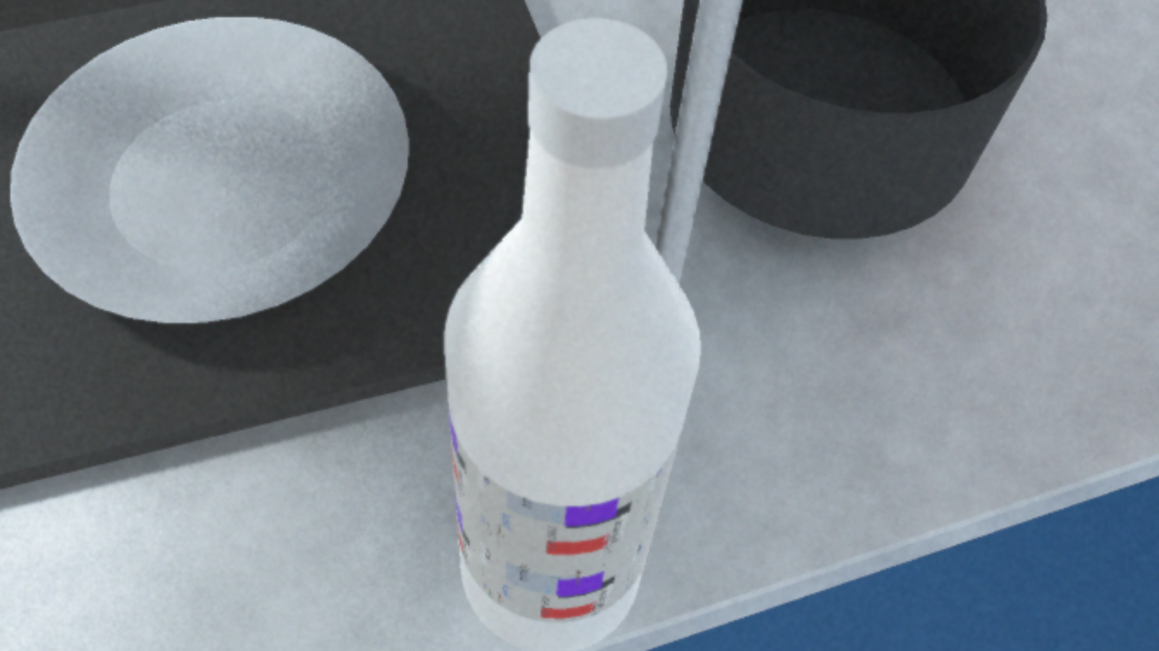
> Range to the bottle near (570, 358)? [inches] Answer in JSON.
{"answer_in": 12.5}
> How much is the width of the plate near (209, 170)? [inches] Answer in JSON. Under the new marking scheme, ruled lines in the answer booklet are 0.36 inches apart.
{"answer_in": 7.6}
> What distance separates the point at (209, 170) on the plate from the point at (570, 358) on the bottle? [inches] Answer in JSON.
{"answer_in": 13.5}
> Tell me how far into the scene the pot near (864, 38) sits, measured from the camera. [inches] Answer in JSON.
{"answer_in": 26.8}
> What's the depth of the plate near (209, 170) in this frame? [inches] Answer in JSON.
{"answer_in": 24}
